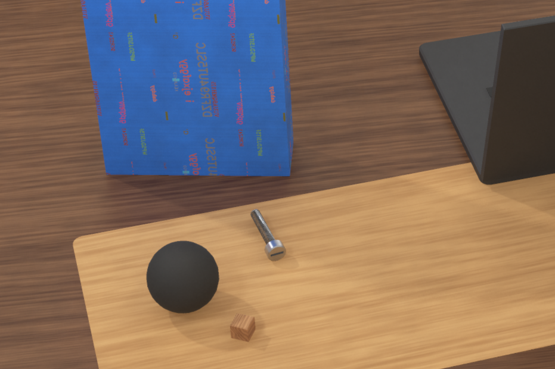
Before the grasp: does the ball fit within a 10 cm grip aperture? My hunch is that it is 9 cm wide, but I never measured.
yep
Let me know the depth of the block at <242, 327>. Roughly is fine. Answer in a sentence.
It's 154 cm away.
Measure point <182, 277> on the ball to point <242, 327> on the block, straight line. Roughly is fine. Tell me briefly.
Looks like 7 cm.
